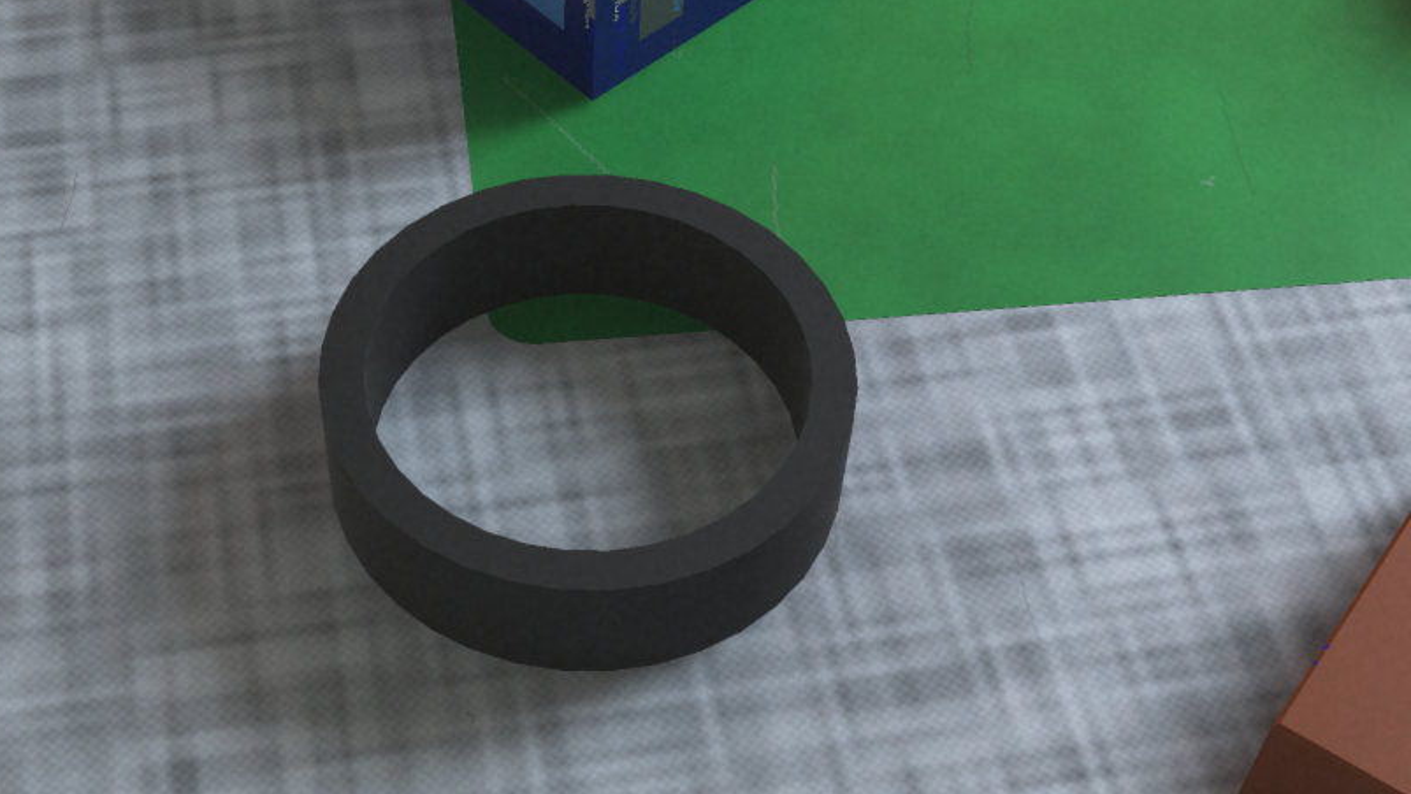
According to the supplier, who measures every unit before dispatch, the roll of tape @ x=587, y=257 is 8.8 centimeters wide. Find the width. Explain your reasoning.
Physical size: about 8.8 cm (given)
Answer: 8.8 cm
